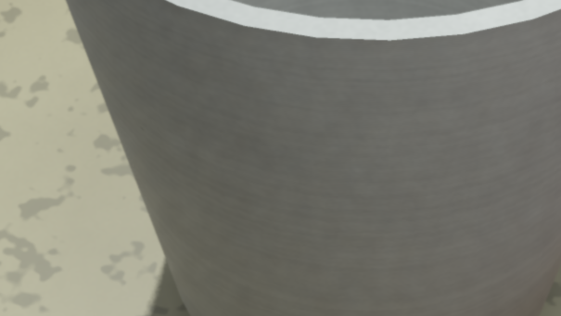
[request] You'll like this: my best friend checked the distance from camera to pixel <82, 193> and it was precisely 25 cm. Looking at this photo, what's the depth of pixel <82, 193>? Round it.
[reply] 25 cm
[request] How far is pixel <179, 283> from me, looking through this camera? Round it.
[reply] 22 cm
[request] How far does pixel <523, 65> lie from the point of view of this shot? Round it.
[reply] 16 cm
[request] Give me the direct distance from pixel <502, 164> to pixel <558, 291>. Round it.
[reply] 6 cm
